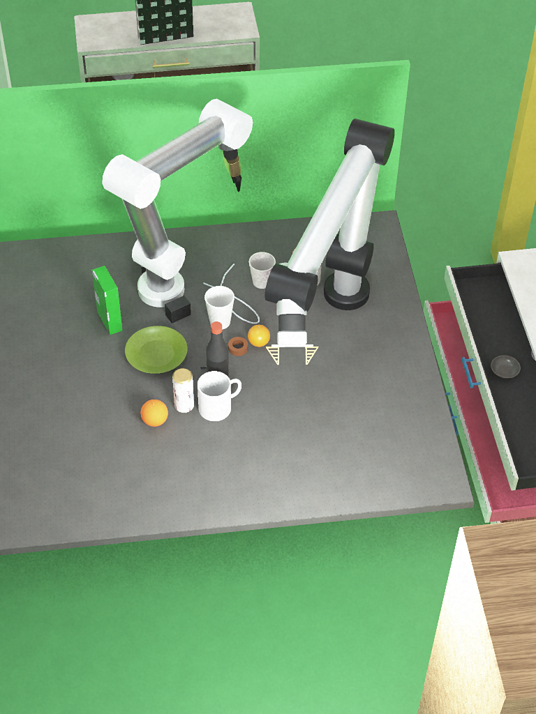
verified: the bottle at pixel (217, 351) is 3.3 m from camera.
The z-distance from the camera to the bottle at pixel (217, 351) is 3.3 m.
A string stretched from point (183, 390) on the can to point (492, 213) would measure 1.9 m.
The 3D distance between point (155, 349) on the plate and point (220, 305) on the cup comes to 0.2 m.
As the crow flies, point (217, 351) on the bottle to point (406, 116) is 2.1 m.
